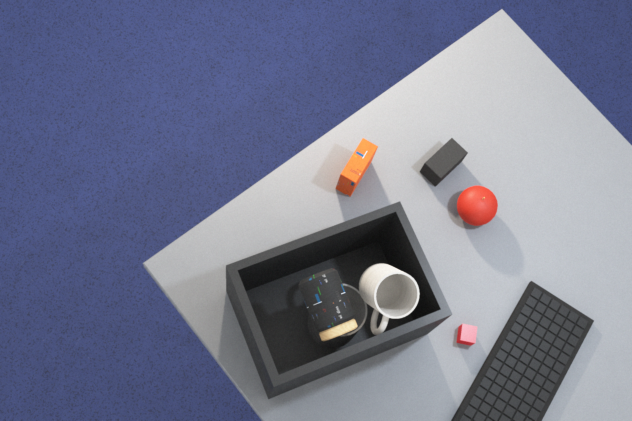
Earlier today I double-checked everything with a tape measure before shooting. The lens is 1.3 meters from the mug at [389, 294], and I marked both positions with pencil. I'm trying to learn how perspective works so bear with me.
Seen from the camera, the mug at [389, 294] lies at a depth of 1.3 meters.
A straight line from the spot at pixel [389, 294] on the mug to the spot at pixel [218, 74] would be 1.1 meters long.
